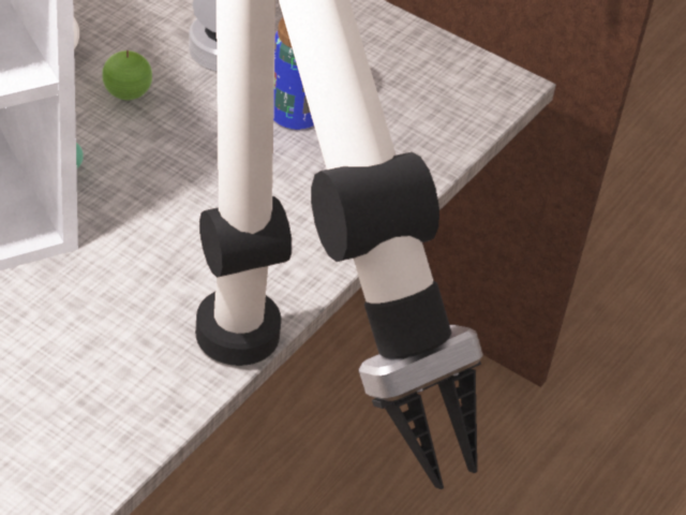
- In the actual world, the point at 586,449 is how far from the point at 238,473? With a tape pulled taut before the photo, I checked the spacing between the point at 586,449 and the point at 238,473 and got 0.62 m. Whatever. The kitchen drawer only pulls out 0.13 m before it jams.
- 0.62 m
